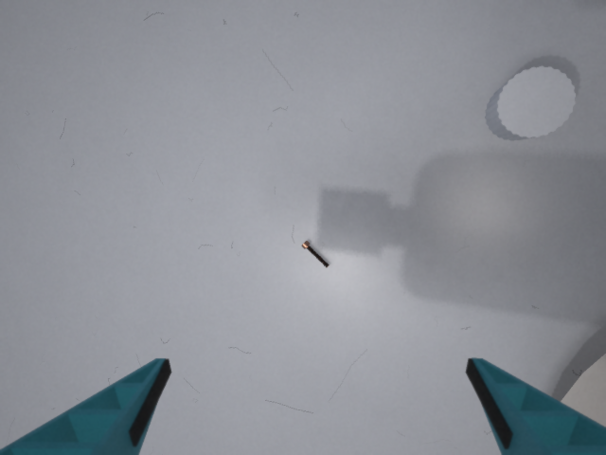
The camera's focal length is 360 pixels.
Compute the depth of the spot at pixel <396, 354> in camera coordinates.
0.205 m.
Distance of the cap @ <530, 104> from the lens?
0.138 m.
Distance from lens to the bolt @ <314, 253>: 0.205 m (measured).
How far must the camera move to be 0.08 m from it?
0.125 m.
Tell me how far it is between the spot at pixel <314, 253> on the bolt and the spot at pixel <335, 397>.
0.093 m.
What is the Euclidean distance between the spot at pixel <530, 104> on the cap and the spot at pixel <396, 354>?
0.141 m.
